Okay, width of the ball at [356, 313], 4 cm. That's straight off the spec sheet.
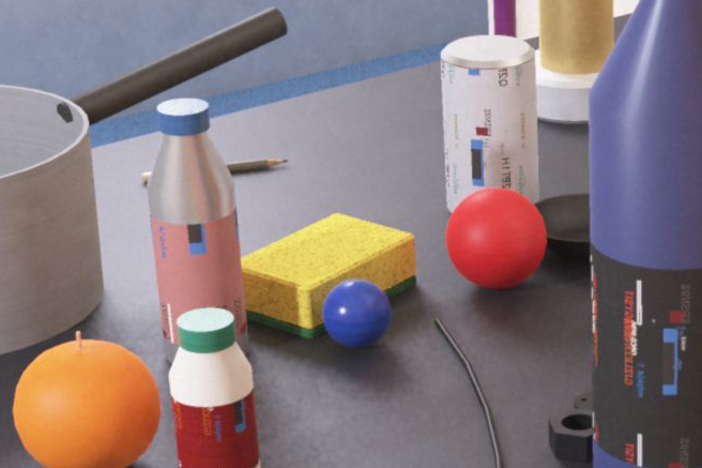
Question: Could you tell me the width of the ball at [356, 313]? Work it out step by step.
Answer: Physical size ≈ 4.0 cm (from the question)
So the width is 4.0 cm.
